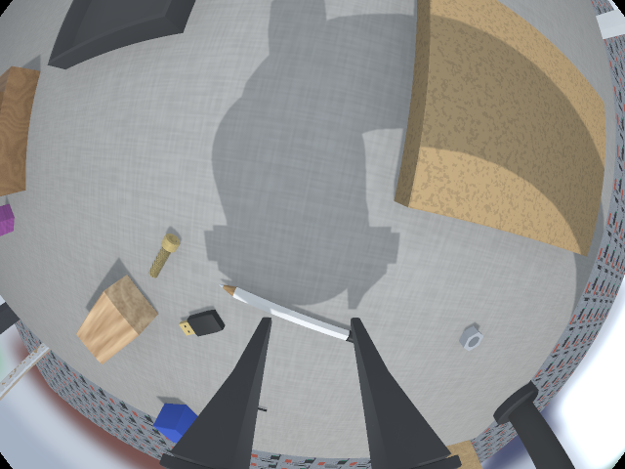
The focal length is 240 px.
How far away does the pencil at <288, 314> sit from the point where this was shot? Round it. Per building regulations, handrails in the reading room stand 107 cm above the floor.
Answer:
15 cm
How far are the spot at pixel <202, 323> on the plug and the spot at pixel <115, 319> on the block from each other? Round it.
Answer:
7 cm
